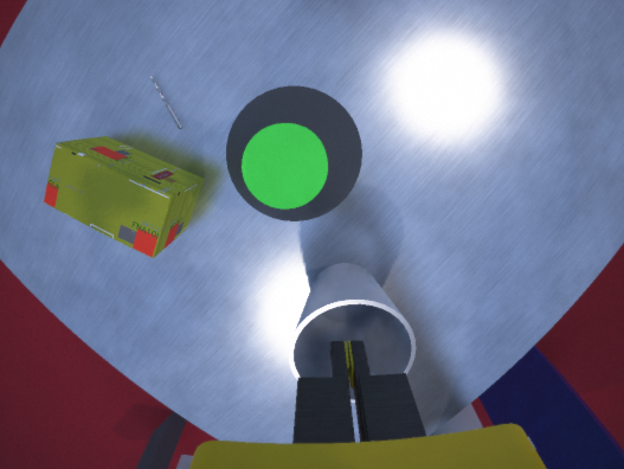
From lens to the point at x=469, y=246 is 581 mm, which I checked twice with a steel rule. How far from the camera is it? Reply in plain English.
Along the camera's viewing axis, the point at x=469, y=246 is 581 mm out.
